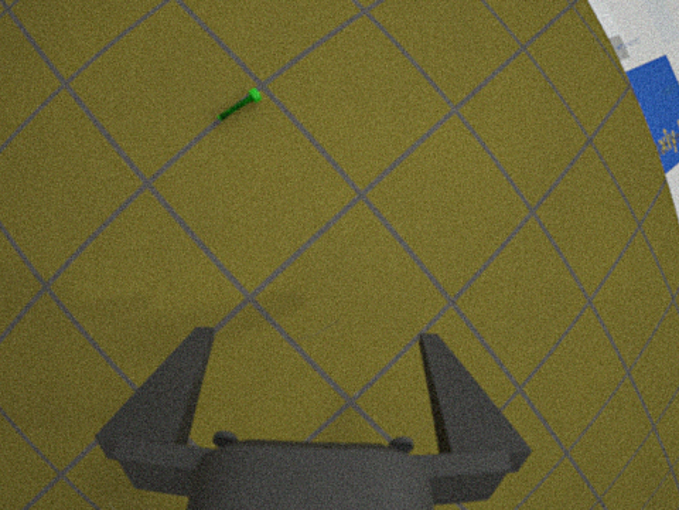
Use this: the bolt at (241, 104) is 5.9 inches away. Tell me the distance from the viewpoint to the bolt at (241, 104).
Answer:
5.9 inches.
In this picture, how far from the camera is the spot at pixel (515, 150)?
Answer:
7.1 inches.
